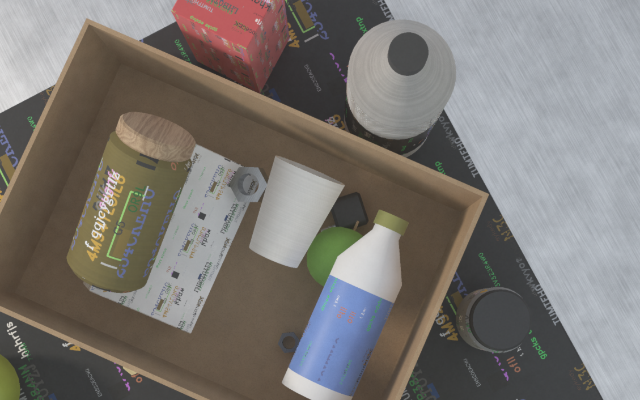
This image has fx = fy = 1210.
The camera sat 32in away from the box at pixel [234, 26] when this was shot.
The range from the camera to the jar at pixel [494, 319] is 34in.
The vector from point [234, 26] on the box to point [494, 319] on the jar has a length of 11in.
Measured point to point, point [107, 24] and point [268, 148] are 30in apart.
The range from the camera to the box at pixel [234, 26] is 32in.
